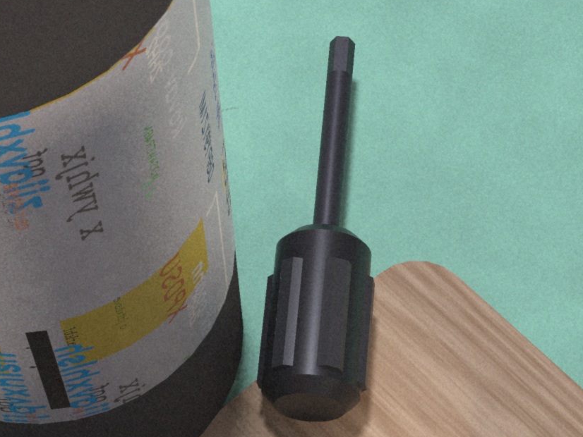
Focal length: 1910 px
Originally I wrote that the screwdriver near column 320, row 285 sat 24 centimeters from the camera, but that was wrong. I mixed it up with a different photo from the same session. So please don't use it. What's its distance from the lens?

40.5 centimeters

